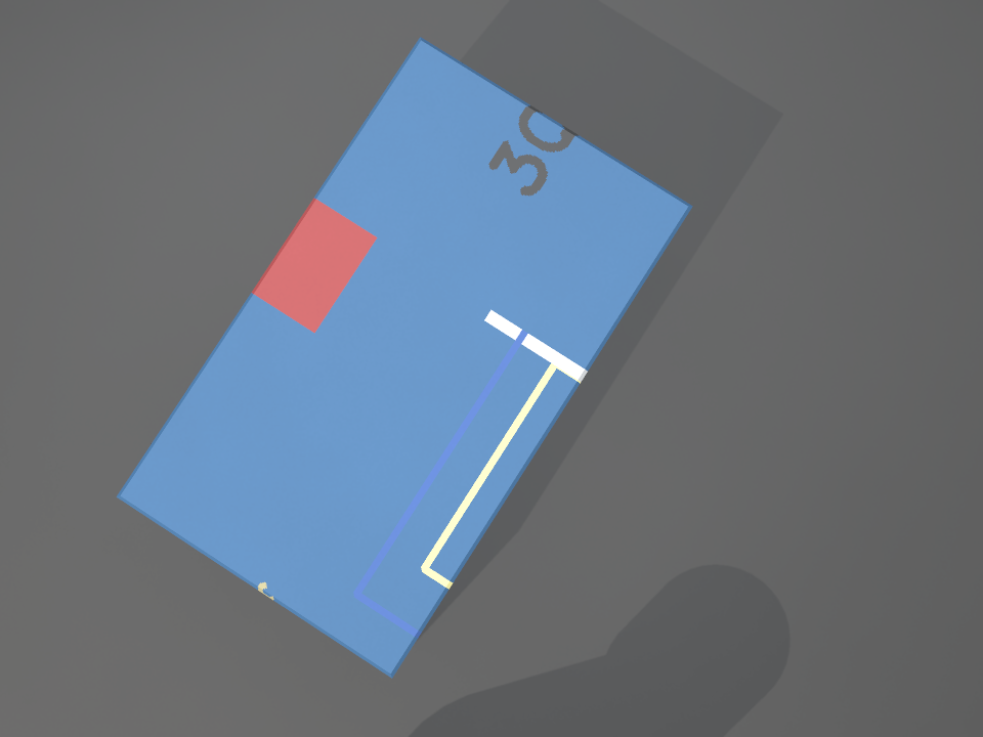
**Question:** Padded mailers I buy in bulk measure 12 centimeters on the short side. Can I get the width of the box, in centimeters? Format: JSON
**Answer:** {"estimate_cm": 7.1}

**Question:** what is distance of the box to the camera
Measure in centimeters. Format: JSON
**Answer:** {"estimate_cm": 26.7}

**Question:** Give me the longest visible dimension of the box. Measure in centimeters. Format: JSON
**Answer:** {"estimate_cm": 12}

